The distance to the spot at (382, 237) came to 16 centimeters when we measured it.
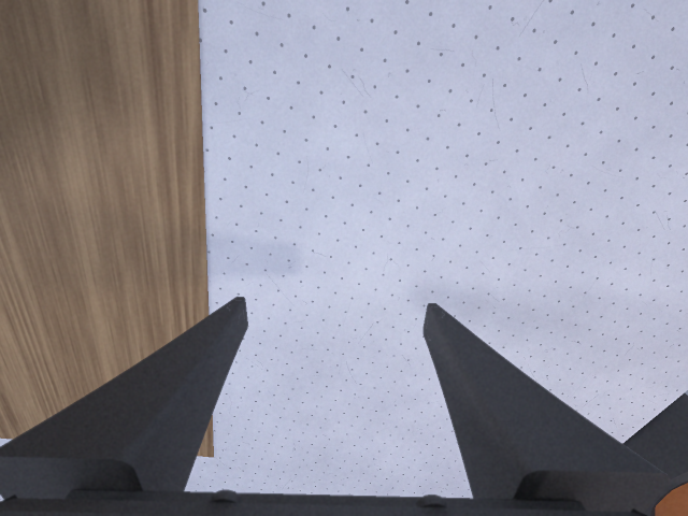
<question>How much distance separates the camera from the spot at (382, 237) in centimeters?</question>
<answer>16 centimeters.</answer>
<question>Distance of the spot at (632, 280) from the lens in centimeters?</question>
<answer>17.2 centimeters.</answer>
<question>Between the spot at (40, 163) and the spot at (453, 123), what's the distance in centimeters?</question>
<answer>18.7 centimeters.</answer>
